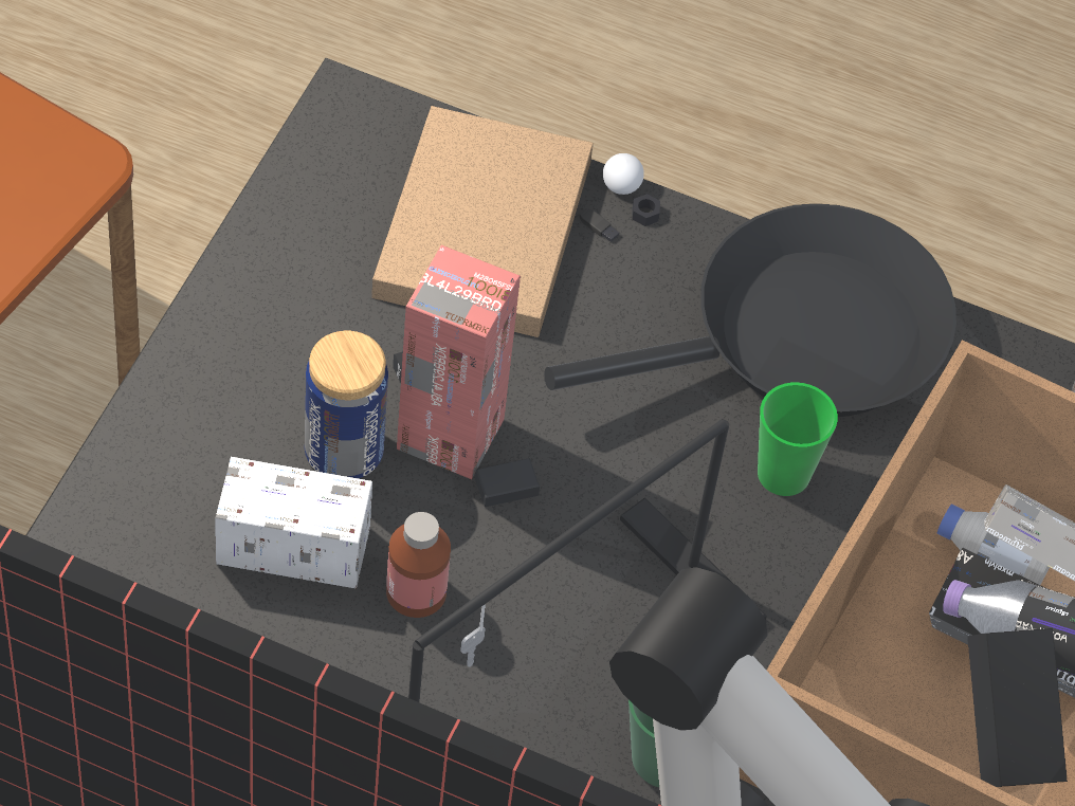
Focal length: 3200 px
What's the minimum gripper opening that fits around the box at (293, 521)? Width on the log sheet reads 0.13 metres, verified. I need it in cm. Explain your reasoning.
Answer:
True size ≈ 13.0 cm, as given
No estimate is needed, so the answer is 13.0 cm.
